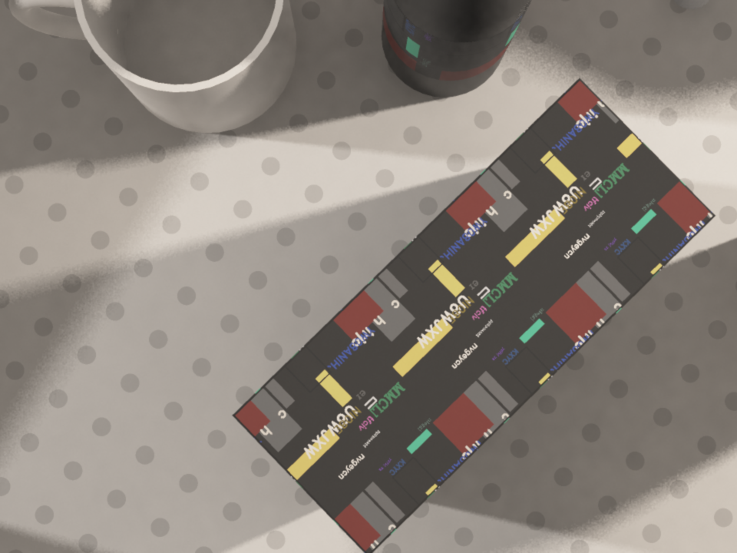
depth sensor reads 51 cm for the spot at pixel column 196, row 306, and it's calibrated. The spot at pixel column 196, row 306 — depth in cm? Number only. 51
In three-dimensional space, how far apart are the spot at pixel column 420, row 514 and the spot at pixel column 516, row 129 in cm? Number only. 15.5
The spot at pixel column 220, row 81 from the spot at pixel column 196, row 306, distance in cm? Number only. 11.2
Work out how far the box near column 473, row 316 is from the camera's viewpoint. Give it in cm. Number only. 34.7
